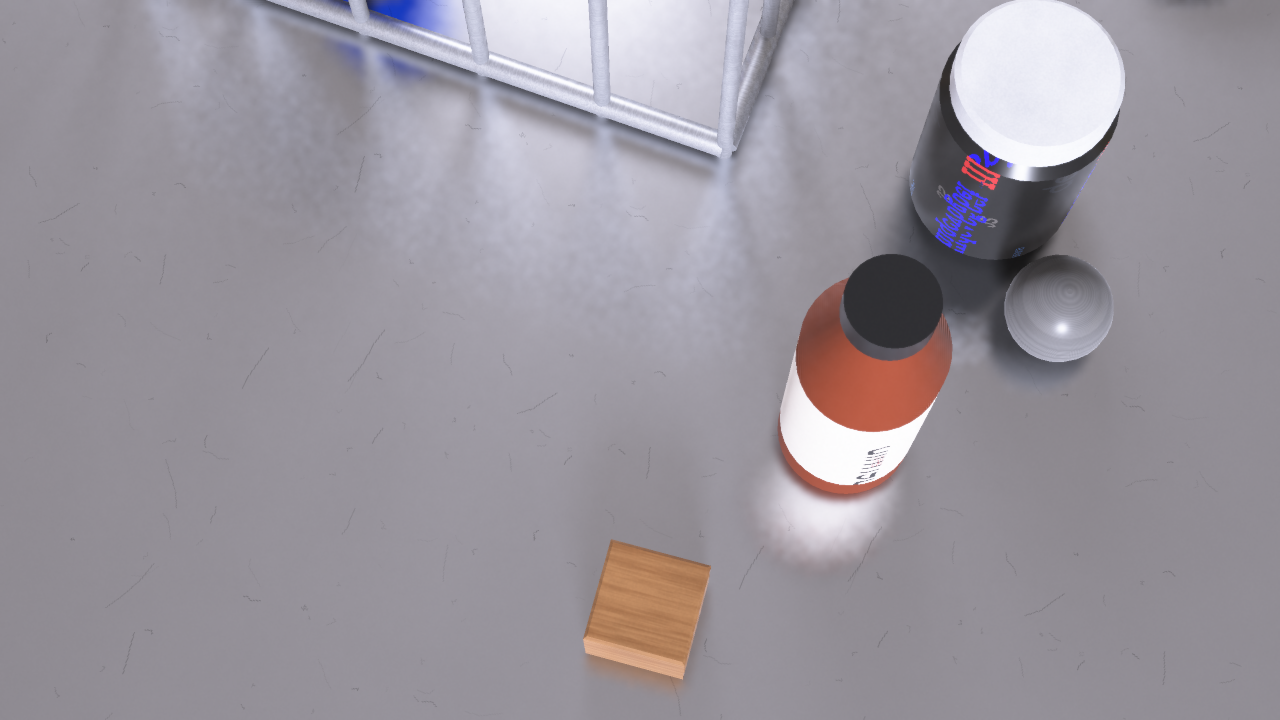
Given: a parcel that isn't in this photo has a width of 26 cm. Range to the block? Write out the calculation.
Real size: about 3.6 cm
Edges: (595, 595), (697, 622)
Size in the image = sqrt((697 - 595)^2 + (622 - 595)^2) = 106 px
Focal length: about 1980 px
Distance = focal length * real size / size in the image = 1980 * 3.6 / 106 = 67.2 cm
